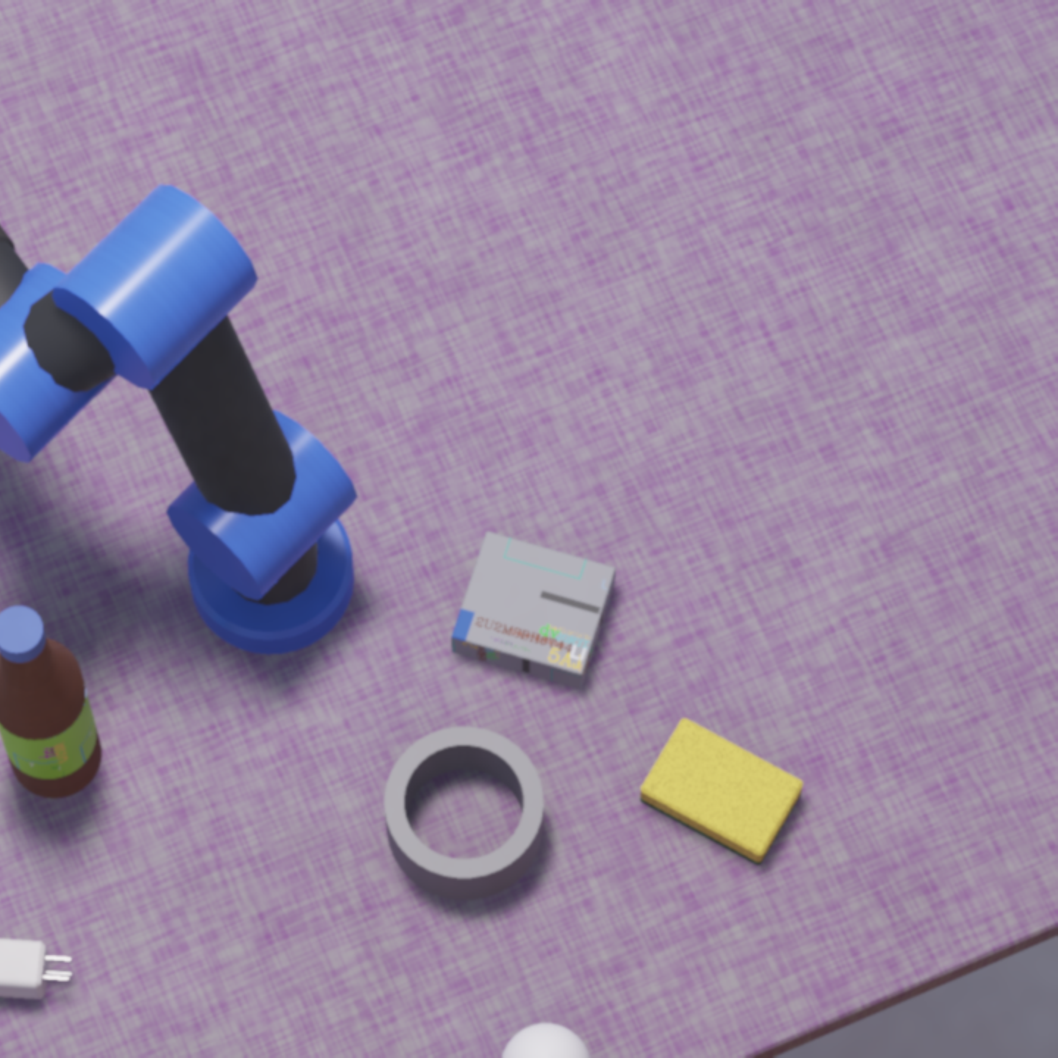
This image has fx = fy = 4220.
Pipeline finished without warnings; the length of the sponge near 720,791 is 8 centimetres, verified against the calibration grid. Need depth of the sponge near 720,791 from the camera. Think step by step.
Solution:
Actual span ~ 8.0 cm, as given
Edges: (659, 757), (782, 824)
Span in pixels = sqrt((782 - 659)**2 + (824 - 757)**2) = 140 px
Distance = focal length * actual span / span in pixels = 4220 * 8.0 / 140 = 241.1 cm
